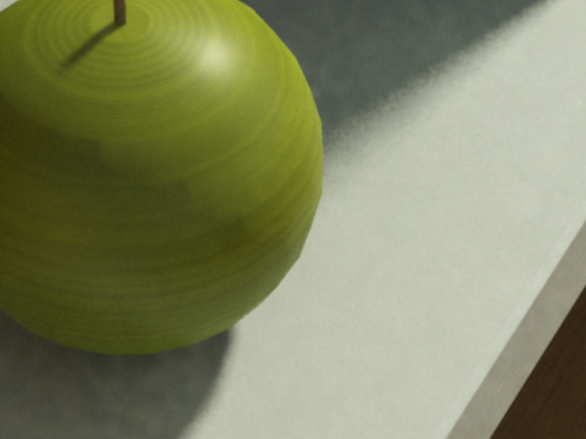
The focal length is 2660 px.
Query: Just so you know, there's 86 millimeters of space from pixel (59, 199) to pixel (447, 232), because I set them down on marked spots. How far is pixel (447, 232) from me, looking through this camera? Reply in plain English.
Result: The depth is 459 millimeters.
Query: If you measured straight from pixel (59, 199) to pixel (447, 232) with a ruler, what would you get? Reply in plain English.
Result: 86 millimeters, going by the figure you gave.
